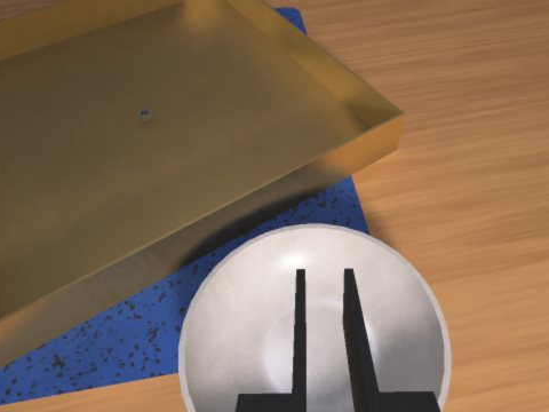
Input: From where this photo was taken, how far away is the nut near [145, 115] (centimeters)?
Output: 34.8 centimetres
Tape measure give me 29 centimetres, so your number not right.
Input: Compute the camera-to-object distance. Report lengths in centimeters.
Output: 29 centimetres
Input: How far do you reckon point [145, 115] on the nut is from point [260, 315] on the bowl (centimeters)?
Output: 16.8 centimetres
